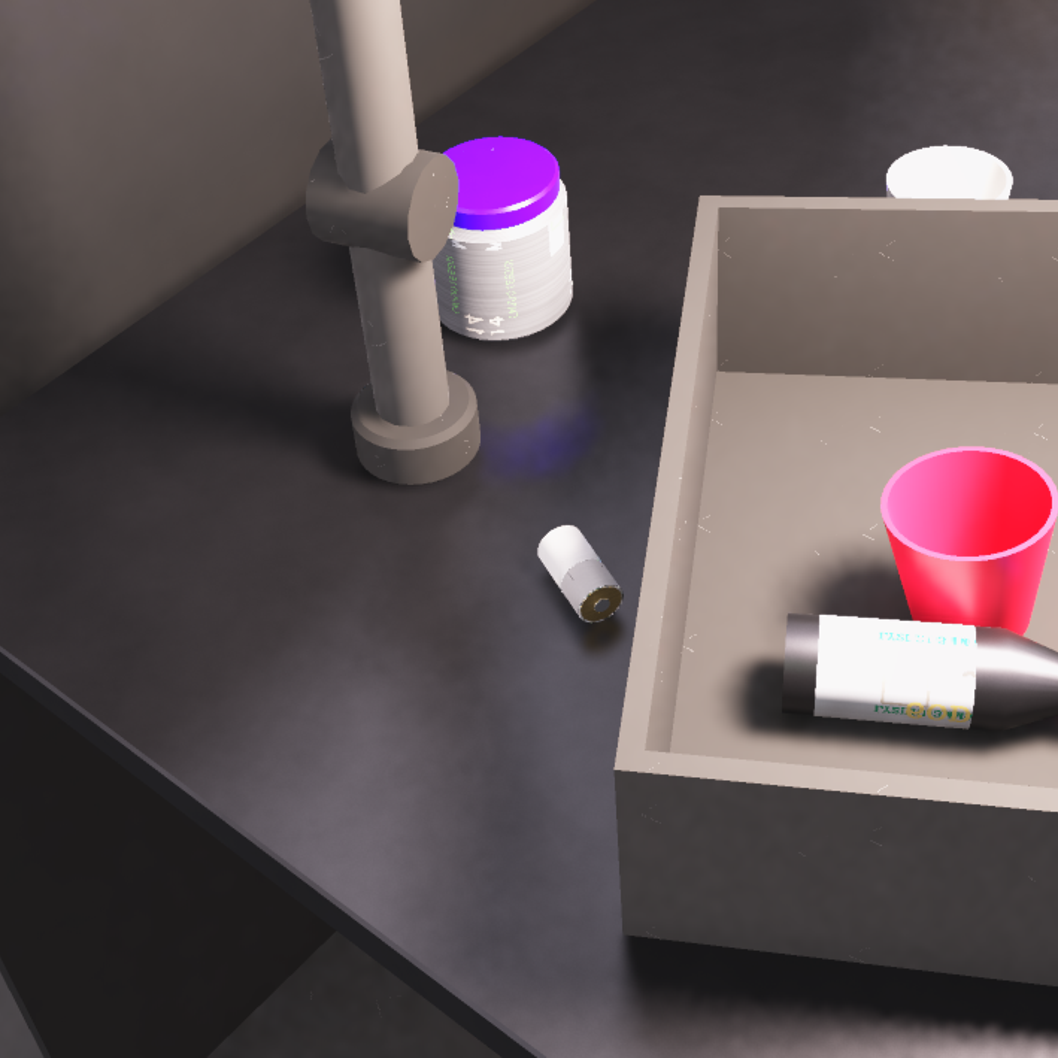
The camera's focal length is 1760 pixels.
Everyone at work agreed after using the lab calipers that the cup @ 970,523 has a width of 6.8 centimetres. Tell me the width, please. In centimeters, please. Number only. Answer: 6.8
